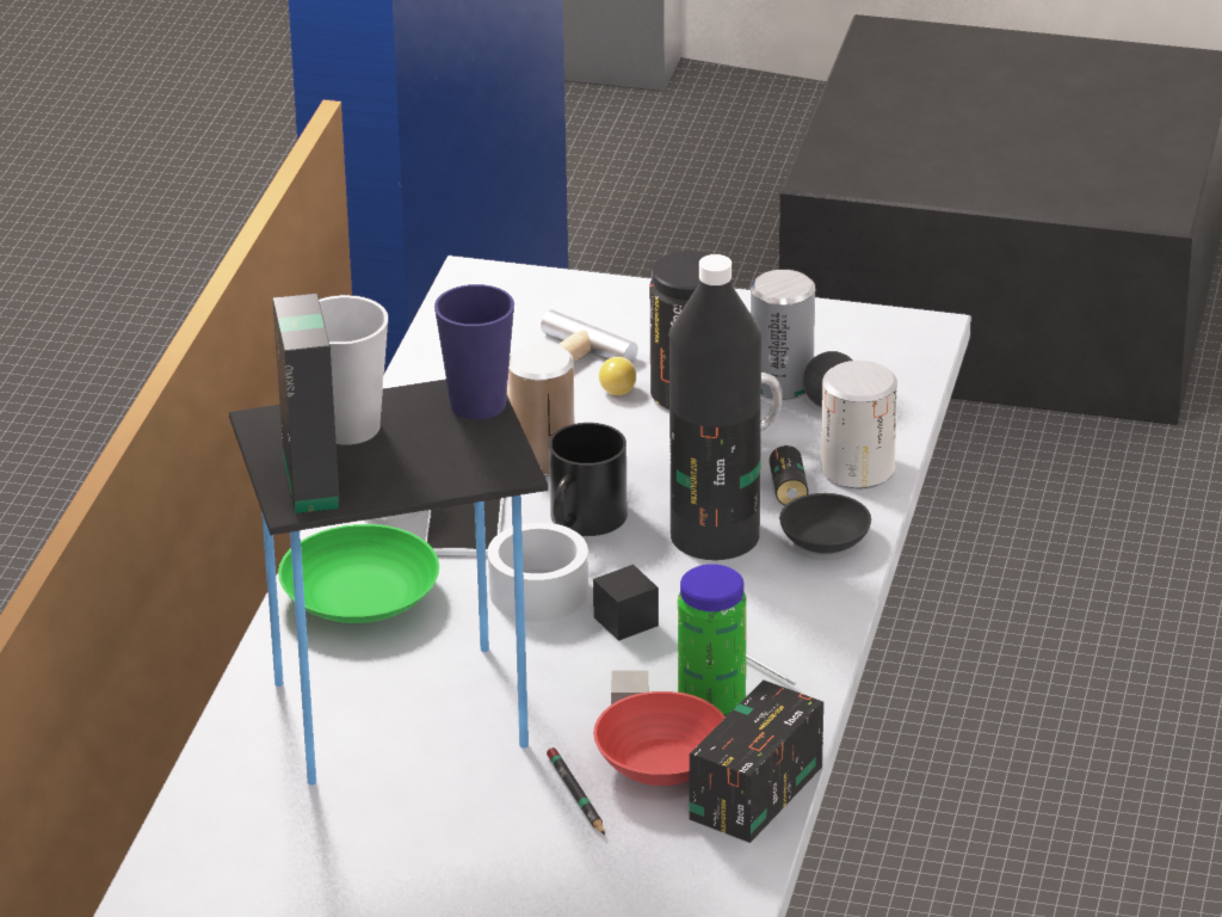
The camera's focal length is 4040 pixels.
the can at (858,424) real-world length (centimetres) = 13
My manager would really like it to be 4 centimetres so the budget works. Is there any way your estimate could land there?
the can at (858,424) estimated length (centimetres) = 13
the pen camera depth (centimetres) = 363
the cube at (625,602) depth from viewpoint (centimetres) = 381
